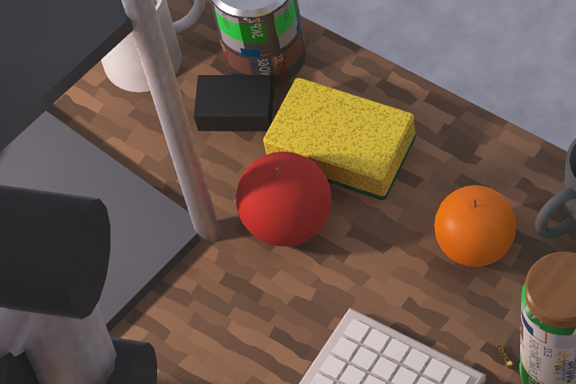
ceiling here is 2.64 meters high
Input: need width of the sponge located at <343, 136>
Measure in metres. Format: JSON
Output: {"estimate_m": 0.08}
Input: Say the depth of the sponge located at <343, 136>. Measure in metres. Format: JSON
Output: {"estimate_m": 1.45}
